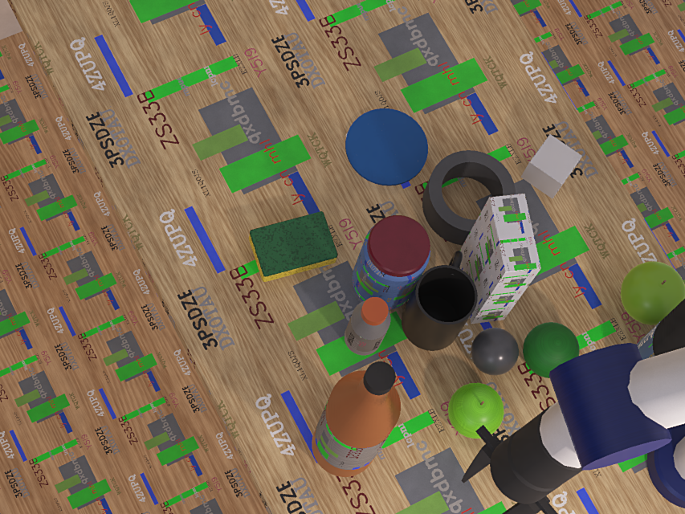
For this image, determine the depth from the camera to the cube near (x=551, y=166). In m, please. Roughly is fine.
1.8 m
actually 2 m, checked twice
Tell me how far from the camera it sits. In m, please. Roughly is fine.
2 m
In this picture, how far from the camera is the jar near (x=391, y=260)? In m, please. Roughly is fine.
1.8 m
